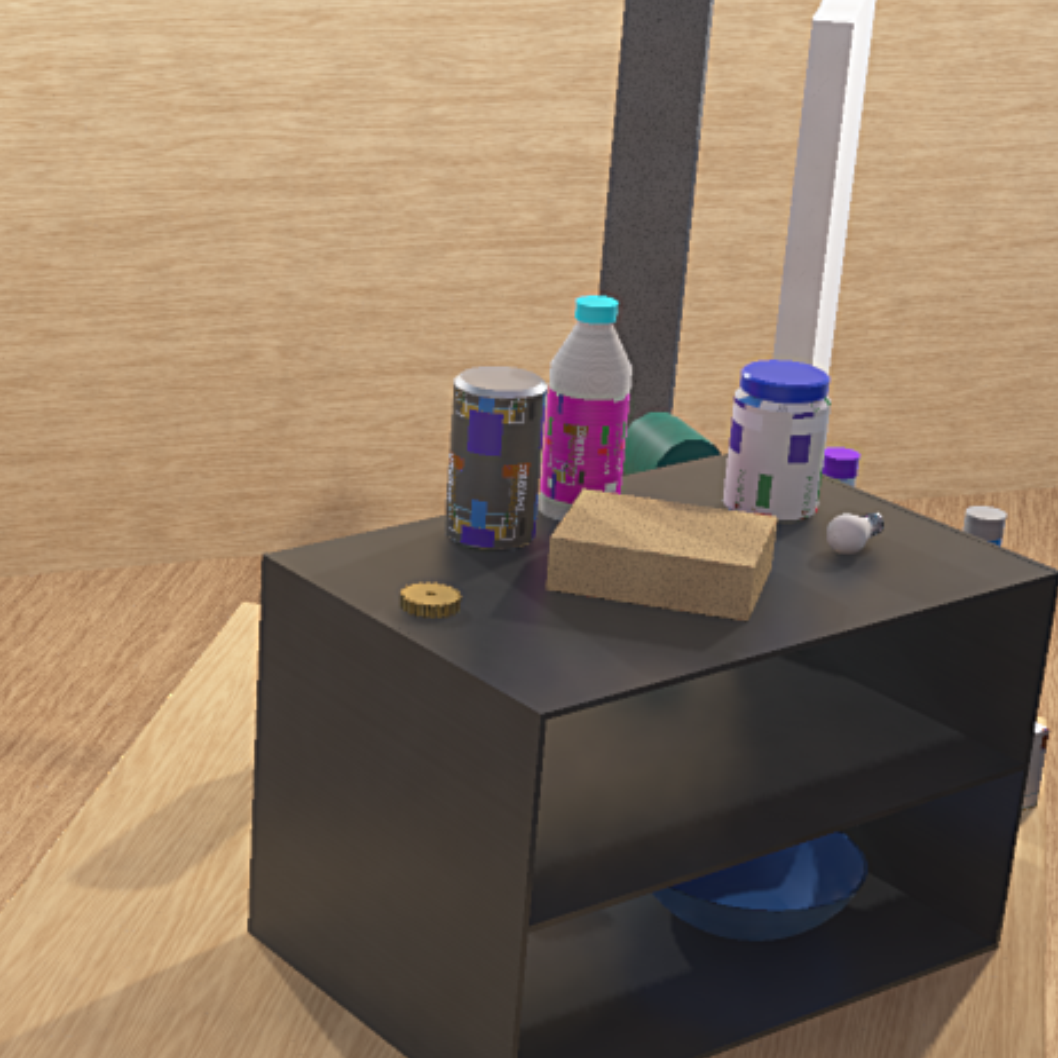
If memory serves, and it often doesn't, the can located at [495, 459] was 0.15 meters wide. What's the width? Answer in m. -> around 0.06 meters
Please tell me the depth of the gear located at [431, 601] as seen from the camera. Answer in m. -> around 1.71 meters
